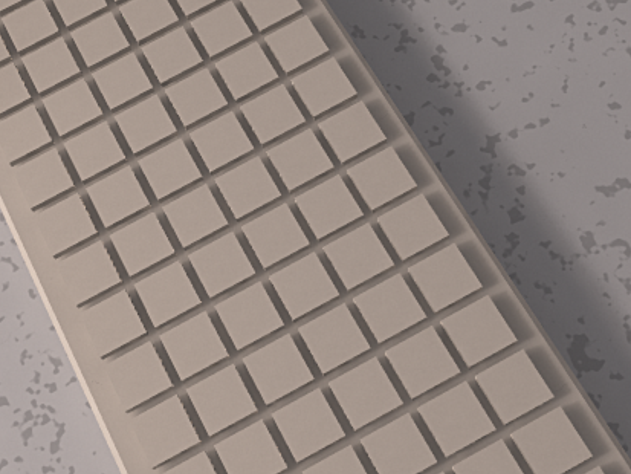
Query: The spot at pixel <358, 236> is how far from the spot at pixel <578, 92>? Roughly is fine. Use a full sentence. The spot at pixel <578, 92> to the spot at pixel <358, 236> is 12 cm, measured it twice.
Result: Taking depth into account, the spot at pixel <578, 92> and the spot at pixel <358, 236> are 12 cm apart.
